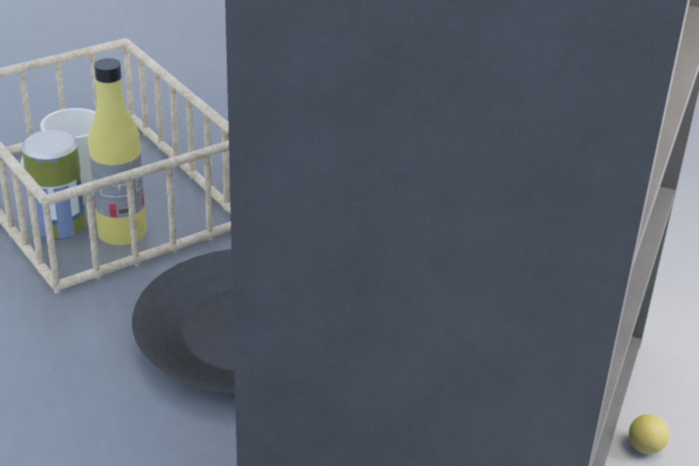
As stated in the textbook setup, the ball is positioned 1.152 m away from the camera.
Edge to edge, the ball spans 0.038 m.
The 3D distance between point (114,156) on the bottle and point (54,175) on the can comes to 0.081 m.
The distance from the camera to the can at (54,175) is 1.389 m.
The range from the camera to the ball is 1.152 m.
